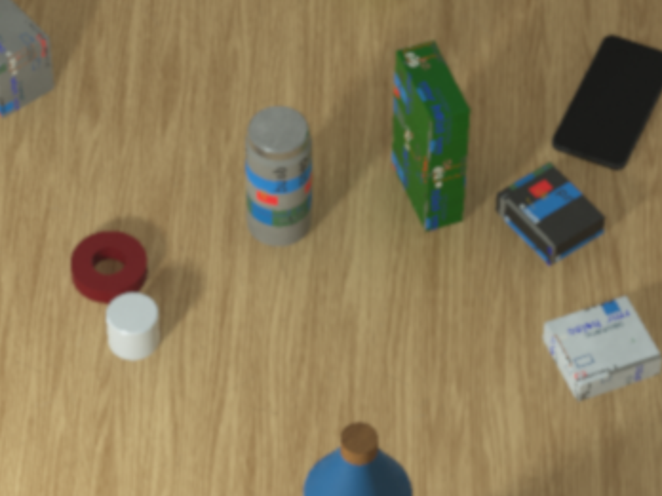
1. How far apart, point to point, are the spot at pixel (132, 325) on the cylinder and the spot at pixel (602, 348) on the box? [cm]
about 43 centimeters
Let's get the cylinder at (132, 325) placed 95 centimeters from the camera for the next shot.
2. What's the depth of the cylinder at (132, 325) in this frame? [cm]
about 278 centimeters
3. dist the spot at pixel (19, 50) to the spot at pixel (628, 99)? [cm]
about 60 centimeters
